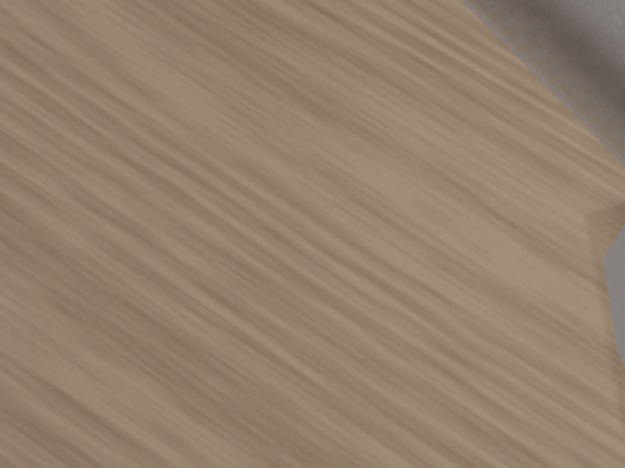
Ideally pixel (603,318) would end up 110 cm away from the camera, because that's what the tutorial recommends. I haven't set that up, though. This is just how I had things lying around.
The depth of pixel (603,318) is 93 cm.
